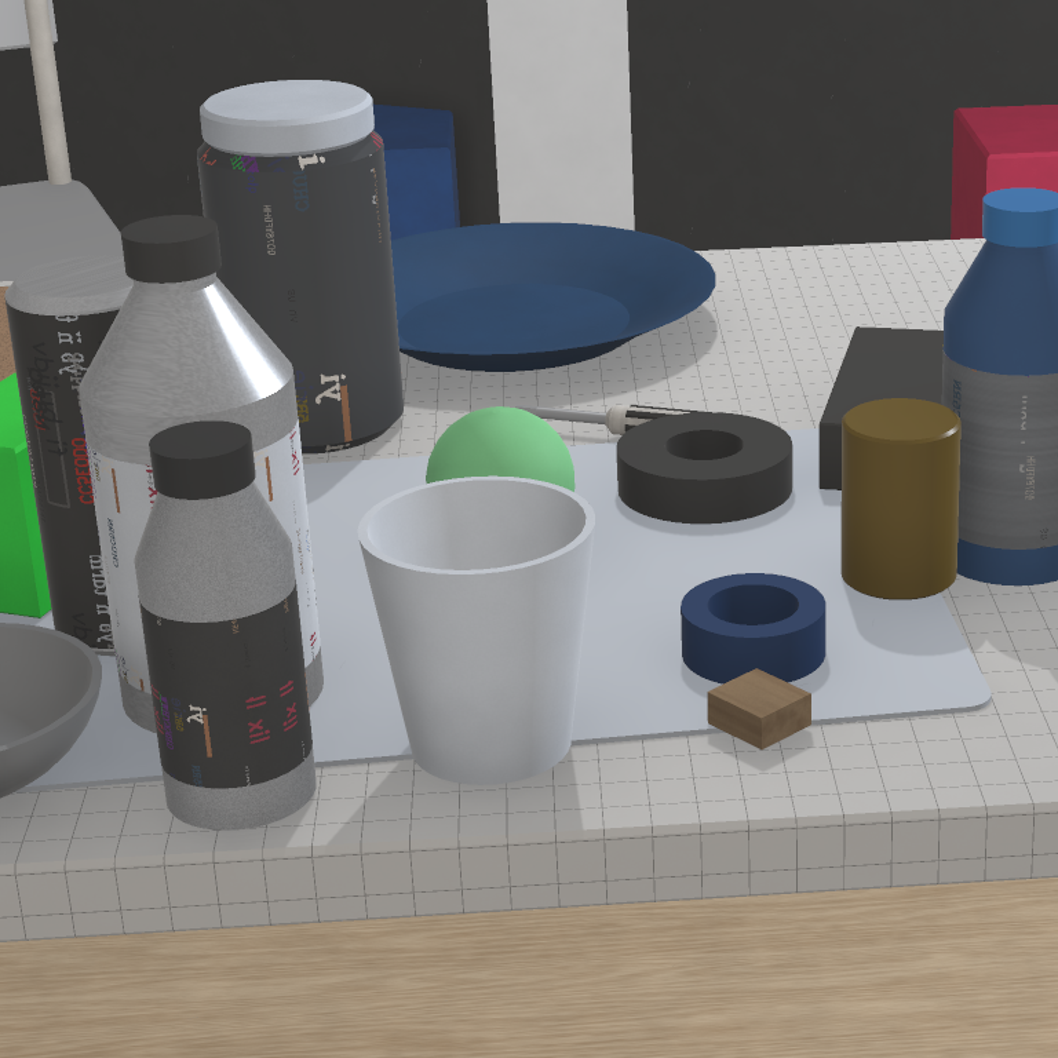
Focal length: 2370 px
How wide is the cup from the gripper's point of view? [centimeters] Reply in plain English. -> For the cup, the width is 6.4 cm.
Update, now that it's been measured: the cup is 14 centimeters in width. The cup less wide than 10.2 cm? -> No
